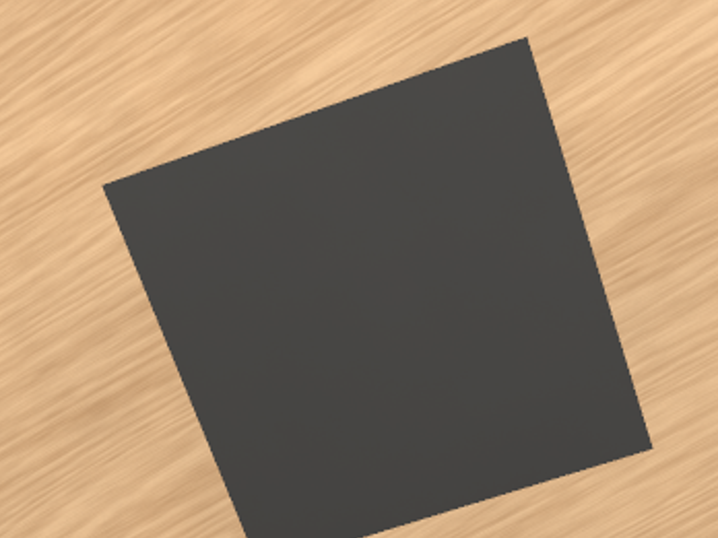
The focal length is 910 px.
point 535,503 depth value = 22.8 centimeters.
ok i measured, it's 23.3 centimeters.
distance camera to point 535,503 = 23.3 centimeters.
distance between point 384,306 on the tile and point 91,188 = 7.7 centimeters.
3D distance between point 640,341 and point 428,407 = 5.6 centimeters.
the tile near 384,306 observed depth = 22.2 centimeters.
